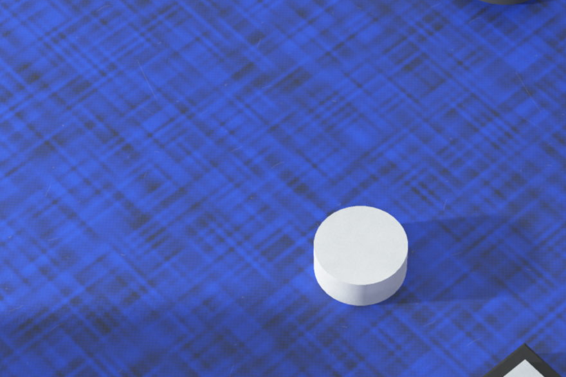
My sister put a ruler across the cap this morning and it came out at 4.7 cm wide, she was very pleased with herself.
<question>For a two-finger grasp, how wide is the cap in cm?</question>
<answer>4.7 centimetres</answer>
